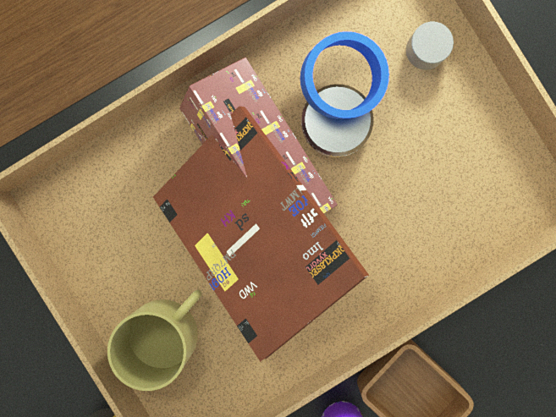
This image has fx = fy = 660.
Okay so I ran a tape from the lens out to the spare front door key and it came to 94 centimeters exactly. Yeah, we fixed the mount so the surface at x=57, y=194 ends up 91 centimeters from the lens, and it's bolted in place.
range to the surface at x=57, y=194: 91 centimeters
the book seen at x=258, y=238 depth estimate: 79 centimeters
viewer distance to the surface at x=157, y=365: 91 centimeters
